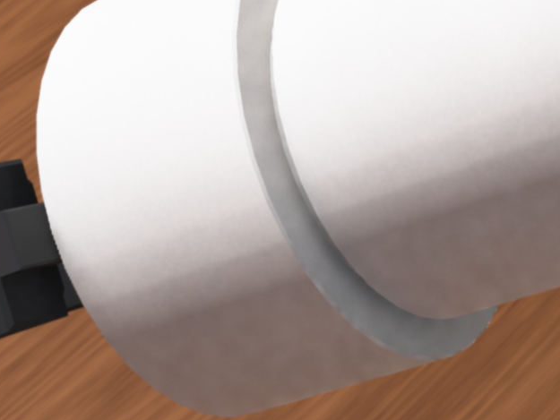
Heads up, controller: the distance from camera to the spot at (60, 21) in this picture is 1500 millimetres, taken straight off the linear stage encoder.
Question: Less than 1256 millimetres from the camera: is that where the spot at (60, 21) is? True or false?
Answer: false

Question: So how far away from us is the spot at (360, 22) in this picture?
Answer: The depth is 491 millimetres.

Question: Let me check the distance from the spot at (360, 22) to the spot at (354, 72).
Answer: I get 11 millimetres.

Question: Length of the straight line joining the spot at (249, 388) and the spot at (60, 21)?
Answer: 986 millimetres

